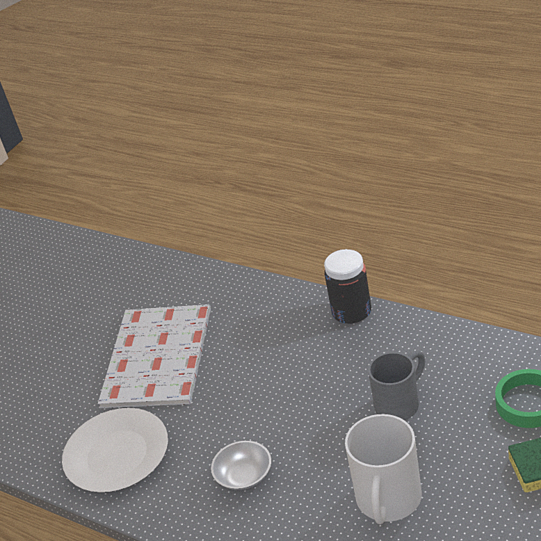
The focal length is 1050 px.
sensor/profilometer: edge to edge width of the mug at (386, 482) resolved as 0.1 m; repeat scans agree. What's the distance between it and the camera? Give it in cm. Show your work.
Real size = 10.0 cm, as given
Edge pixels: (351, 474), (417, 461)
Size in pixels = sqrt((417 - 351)**2 + (474 - 461)**2) = 67 px
Distance from the camera = focal length * real size / size in pixels = 1050 * 10.0 / 67 = 156.7 cm
